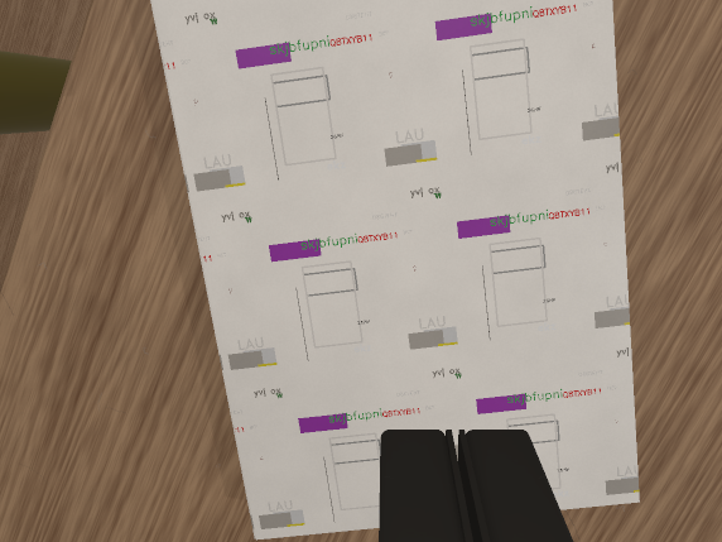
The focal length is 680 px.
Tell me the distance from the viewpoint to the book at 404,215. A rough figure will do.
Estimated at 27 centimeters.

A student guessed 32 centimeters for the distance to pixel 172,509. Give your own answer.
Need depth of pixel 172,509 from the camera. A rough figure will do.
Estimated at 34 centimeters.

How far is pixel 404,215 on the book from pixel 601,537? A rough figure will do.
The distance is about 19 centimeters.

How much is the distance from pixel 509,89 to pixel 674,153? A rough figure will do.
Looks like 8 centimeters.

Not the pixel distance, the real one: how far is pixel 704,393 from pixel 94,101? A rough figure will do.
~30 centimeters

